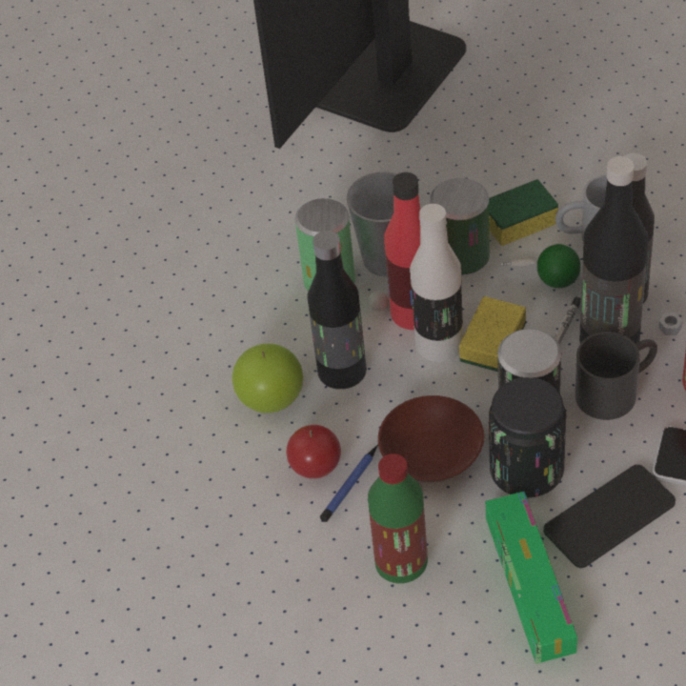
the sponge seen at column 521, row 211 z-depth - 2.25 meters
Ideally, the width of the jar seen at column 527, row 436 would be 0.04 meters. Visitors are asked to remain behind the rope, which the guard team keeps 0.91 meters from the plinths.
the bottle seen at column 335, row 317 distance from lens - 2 meters
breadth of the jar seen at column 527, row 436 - 0.09 meters
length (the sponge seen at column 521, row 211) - 0.09 meters
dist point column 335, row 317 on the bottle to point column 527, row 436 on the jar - 0.28 meters
